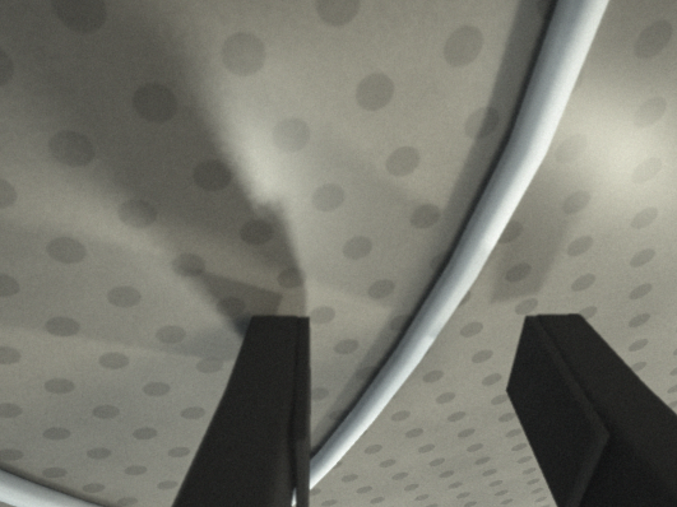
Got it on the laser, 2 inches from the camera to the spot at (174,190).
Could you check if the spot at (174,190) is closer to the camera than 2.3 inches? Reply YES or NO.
YES.
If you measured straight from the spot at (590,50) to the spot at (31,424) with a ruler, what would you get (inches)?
3.6
